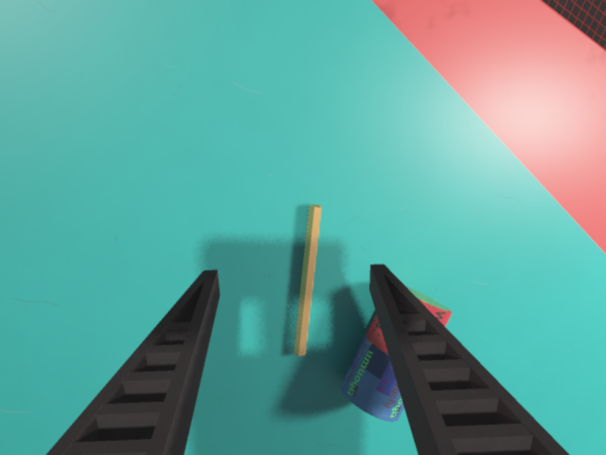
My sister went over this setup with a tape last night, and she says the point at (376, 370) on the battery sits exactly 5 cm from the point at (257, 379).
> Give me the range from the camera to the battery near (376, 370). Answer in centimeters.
19.8
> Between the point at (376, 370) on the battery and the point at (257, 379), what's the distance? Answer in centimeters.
5
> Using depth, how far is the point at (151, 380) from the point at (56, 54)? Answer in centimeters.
11.9
